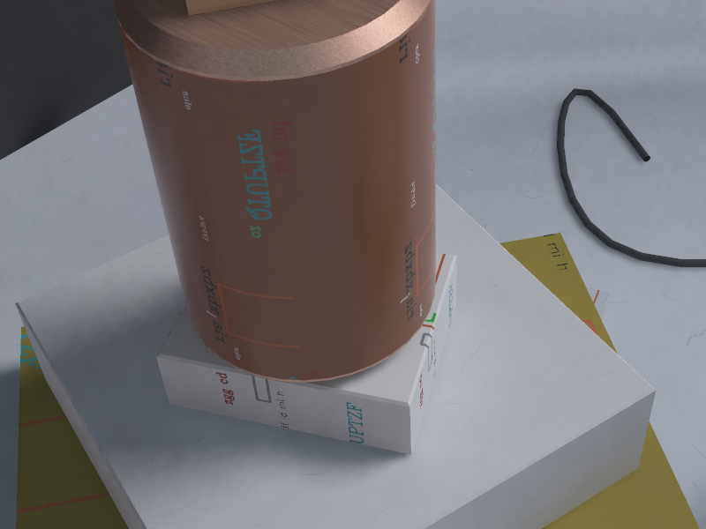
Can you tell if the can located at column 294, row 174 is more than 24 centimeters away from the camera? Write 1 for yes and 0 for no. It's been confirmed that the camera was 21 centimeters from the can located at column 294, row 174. 0
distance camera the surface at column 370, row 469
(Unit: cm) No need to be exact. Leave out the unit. 27
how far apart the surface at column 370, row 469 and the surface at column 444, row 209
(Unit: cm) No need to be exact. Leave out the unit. 9
